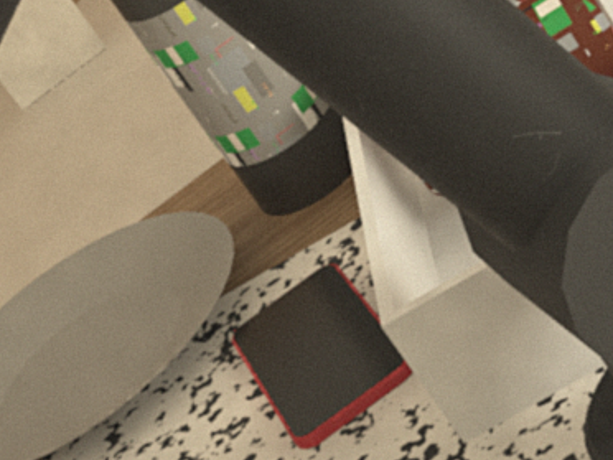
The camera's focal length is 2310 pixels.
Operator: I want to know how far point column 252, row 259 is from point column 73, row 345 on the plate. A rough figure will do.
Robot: Roughly 12 centimetres
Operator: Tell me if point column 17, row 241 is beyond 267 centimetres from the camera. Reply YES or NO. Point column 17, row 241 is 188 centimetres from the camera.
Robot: NO
